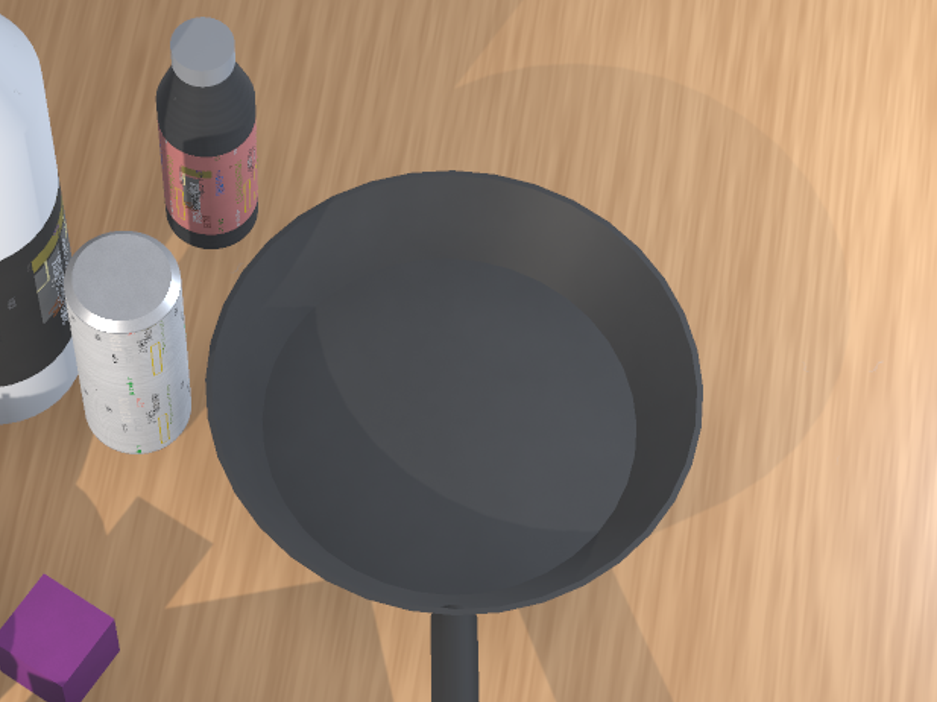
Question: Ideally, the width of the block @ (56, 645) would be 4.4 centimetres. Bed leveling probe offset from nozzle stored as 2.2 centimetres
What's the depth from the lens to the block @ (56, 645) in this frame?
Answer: It's roughly 116.5 centimetres from the lens.

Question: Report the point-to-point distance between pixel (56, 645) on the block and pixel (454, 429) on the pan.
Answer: It comes to 23.2 centimetres.

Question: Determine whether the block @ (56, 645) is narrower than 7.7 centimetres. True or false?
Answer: True.

